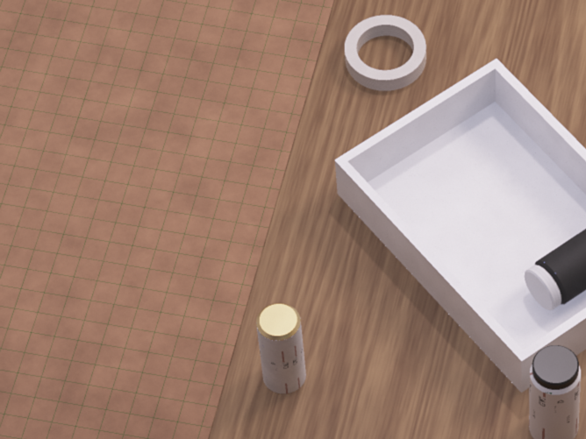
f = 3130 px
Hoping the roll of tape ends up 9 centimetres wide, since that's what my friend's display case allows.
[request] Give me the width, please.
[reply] About 11 centimetres
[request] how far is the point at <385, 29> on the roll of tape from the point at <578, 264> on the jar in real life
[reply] About 48 centimetres
